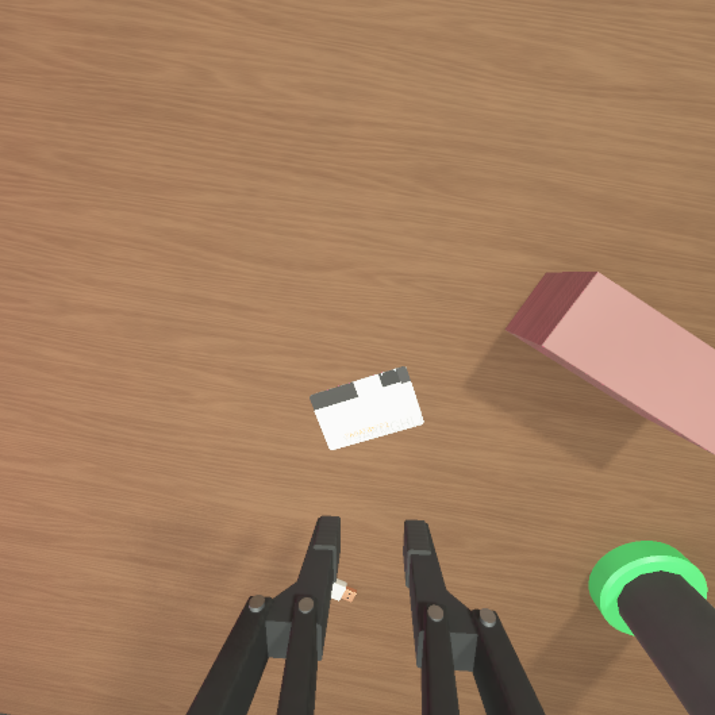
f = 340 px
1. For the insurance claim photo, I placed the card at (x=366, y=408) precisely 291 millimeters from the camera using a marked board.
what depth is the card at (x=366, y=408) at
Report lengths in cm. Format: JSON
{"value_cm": 29.1}
